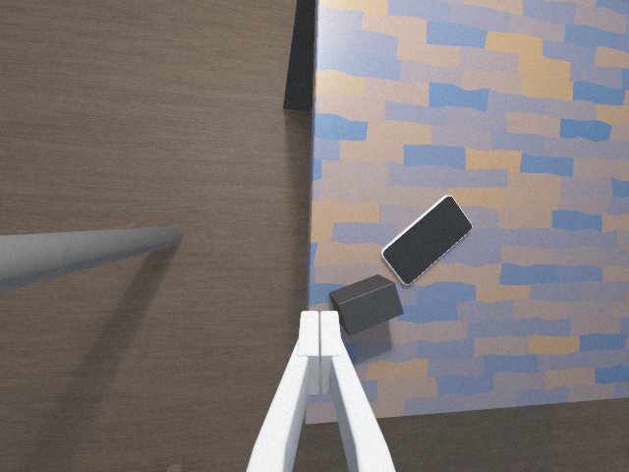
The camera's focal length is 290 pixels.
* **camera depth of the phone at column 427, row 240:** 19 inches
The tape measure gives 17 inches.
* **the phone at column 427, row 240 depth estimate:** 17 inches
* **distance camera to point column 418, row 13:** 16.5 inches
